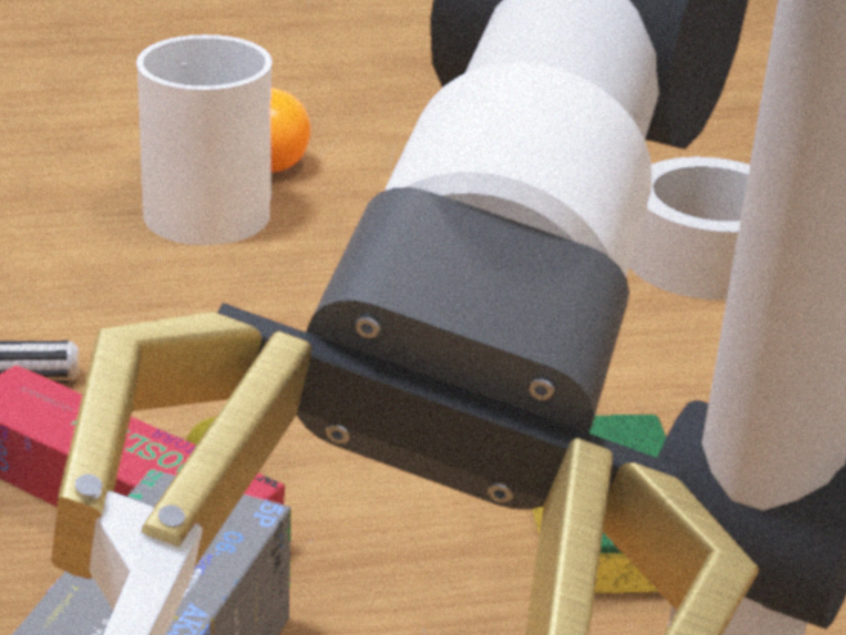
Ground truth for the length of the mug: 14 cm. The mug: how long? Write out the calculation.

True span = 14.0 cm (given)
Answer: 14.0 cm
